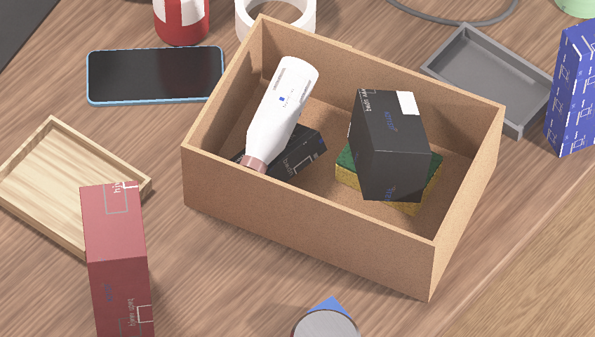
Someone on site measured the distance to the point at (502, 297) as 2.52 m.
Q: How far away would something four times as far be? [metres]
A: 10.08
